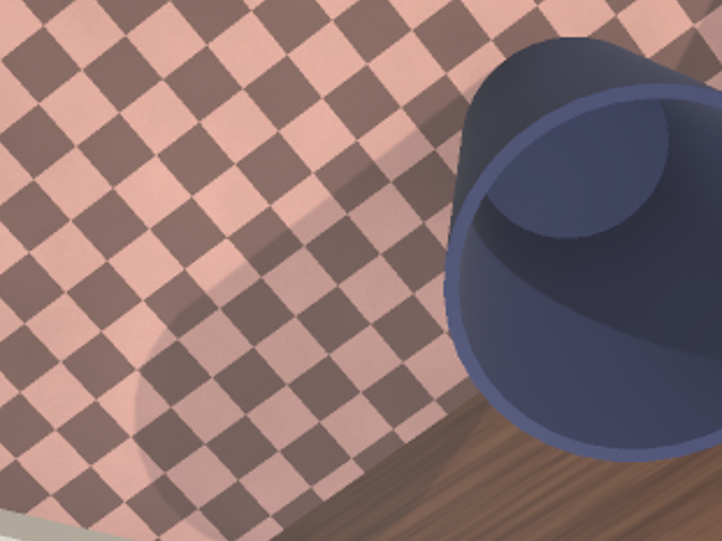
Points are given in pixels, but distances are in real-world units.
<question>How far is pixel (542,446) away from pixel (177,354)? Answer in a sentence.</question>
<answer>Measured in 3D, the distance from pixel (542,446) to pixel (177,354) is 10.7 centimeters.</answer>
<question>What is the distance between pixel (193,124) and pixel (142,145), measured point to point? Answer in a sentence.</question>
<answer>The 3D distance between pixel (193,124) and pixel (142,145) comes to 1.5 centimeters.</answer>
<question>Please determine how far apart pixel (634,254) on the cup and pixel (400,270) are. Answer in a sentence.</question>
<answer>Between pixel (634,254) on the cup and pixel (400,270), the distance is 6.4 centimeters.</answer>
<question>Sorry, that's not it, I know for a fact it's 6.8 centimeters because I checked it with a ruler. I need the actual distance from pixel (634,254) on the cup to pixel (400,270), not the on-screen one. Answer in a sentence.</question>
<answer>Measured in 3D, the distance from pixel (634,254) on the cup to pixel (400,270) is 6.8 centimeters.</answer>
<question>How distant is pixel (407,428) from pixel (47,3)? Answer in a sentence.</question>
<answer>Going straight from pixel (47,3) to pixel (407,428) covers 16.2 centimeters.</answer>
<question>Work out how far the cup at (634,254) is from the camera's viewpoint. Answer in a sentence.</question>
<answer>The camera depth at the cup at (634,254) is 38.8 centimeters.</answer>
